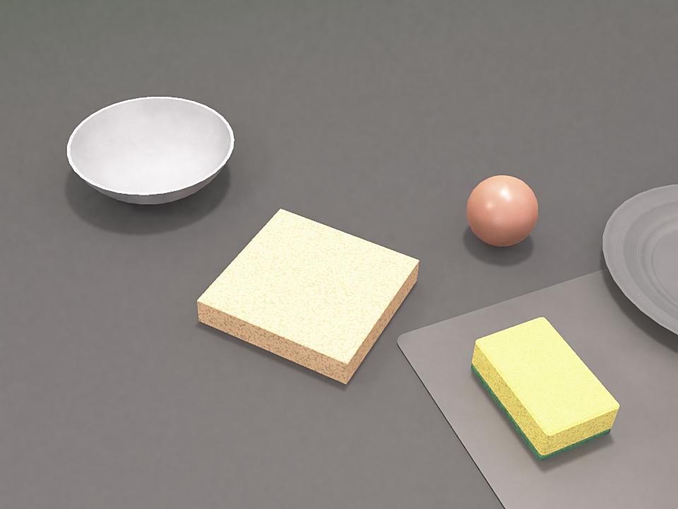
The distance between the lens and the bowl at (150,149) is 39.1 in.
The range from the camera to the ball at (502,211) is 33.9 in.
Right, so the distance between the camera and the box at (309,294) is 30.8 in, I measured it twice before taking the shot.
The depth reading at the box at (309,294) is 30.8 in.
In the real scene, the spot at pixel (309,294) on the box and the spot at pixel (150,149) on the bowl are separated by 10.9 in, point to point.
